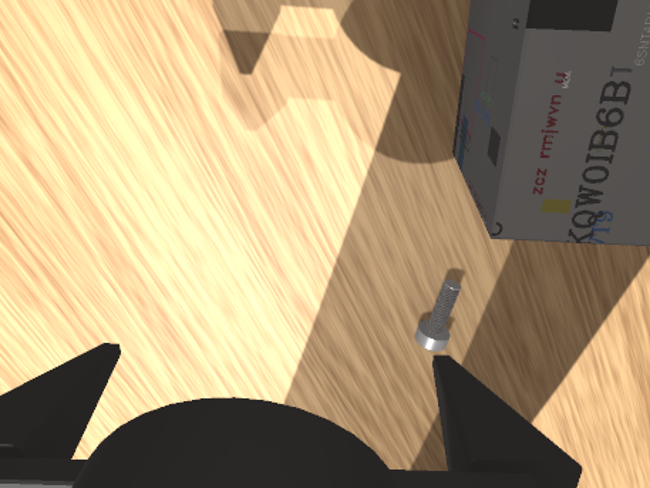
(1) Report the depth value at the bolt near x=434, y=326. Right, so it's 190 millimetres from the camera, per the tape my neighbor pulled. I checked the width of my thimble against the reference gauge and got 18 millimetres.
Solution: 190 millimetres
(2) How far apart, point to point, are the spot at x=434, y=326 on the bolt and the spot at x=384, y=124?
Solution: 73 millimetres
